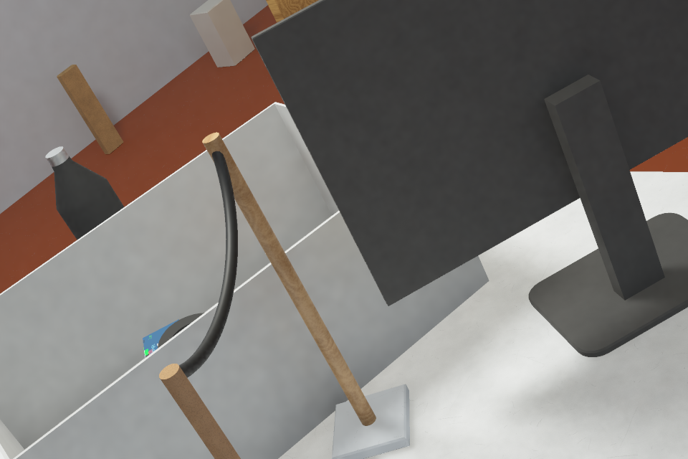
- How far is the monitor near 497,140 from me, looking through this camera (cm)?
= 108.8
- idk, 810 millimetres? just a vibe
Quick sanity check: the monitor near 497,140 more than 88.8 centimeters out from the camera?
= yep
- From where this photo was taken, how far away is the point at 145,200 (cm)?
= 149.2
